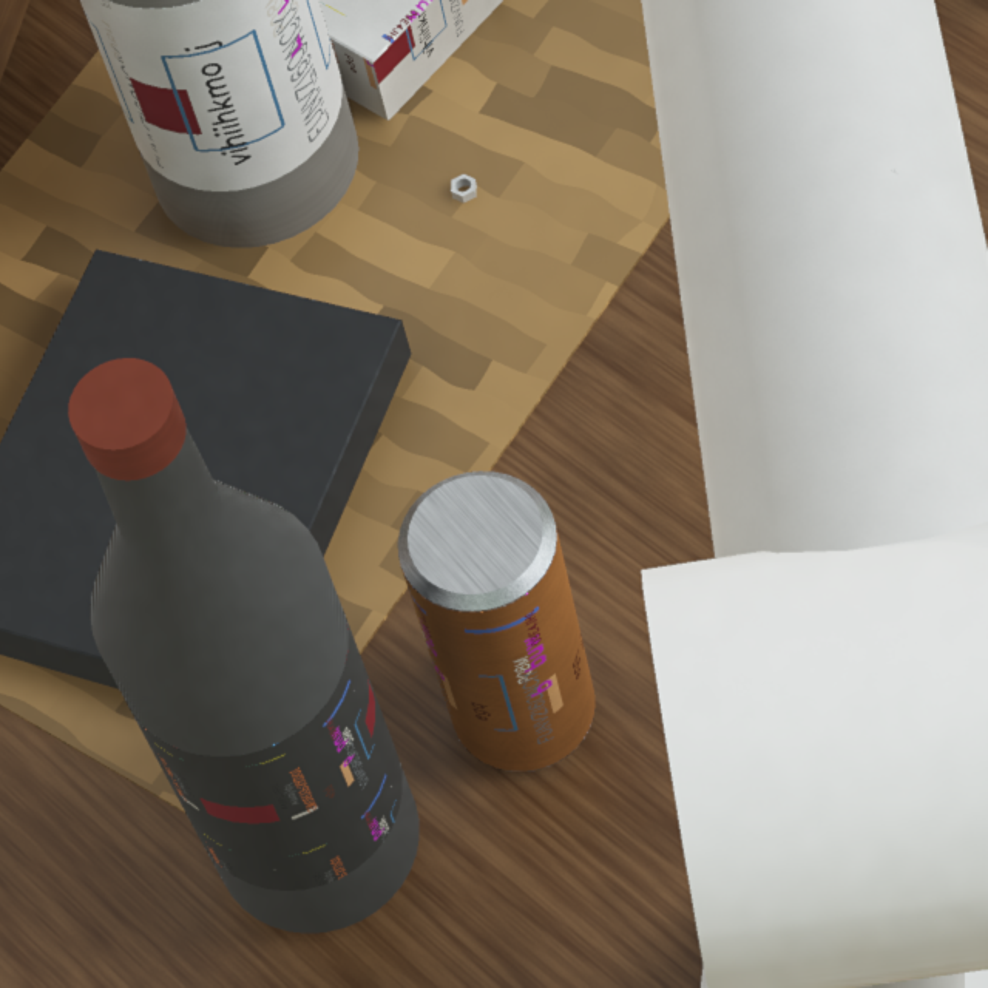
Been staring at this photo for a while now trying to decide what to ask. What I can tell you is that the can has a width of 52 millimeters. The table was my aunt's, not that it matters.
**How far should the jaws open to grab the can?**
52 millimeters

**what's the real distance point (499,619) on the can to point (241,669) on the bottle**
115 millimeters

